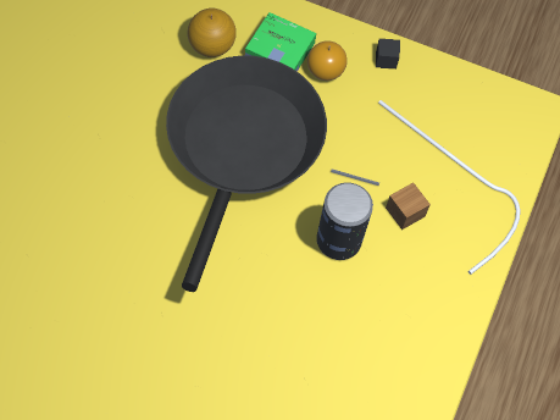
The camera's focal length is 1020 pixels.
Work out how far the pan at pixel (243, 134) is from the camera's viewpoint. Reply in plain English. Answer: It's 1.55 metres away.
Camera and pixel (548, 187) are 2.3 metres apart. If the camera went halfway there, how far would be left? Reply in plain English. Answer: It works out to 1.15 metres.
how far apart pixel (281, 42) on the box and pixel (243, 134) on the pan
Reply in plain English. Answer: It comes to 0.17 metres.
